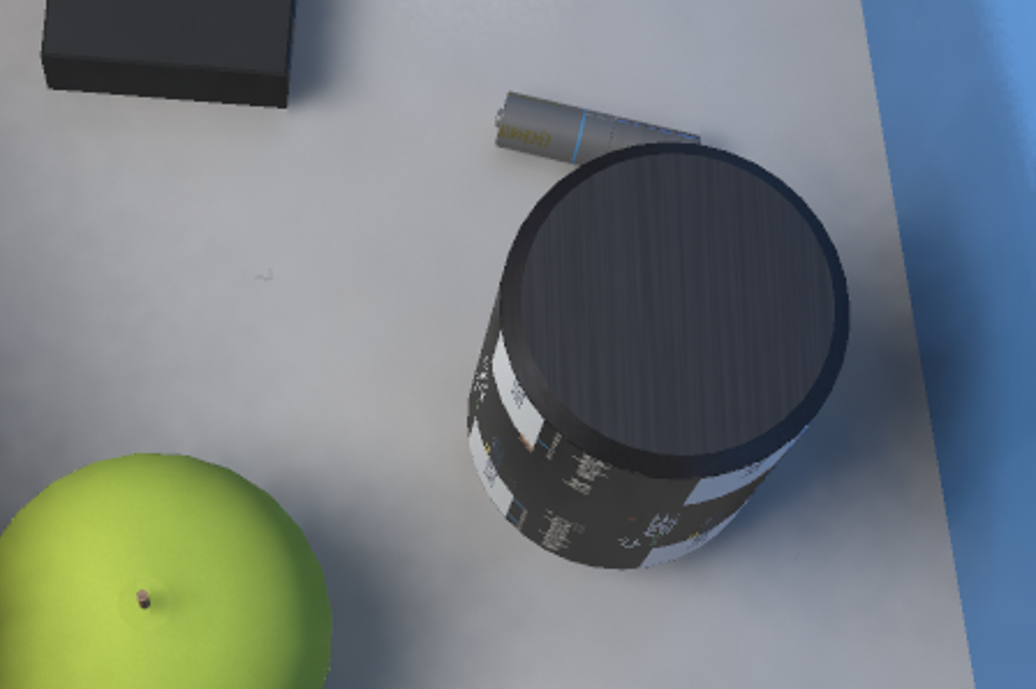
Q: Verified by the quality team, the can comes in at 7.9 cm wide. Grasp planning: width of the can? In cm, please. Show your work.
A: True span = 7.9 cm, as given
No estimate is needed, so the answer is 7.9 cm.
